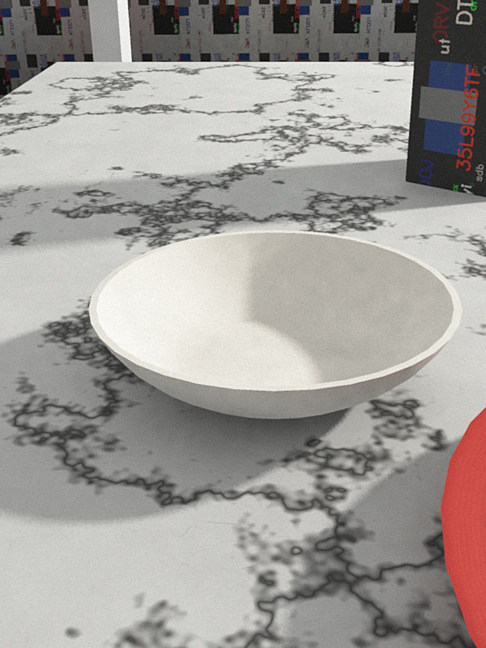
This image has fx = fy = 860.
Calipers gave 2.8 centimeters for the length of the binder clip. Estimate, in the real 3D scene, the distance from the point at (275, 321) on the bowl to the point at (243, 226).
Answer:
Looks like 13.2 centimeters.
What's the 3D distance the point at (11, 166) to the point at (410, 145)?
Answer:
The distance is about 28.3 centimeters.
